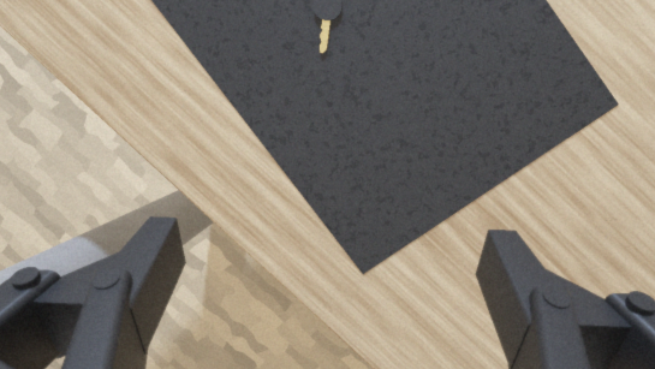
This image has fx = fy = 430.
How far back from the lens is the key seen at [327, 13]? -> Roughly 316 millimetres.
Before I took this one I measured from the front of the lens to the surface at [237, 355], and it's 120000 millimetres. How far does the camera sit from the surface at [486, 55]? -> About 312 millimetres.
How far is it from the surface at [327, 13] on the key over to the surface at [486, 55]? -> Close to 118 millimetres.
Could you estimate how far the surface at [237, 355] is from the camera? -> Roughly 1158 millimetres. The 120000 millimetres figure must have the wrong number or unit.
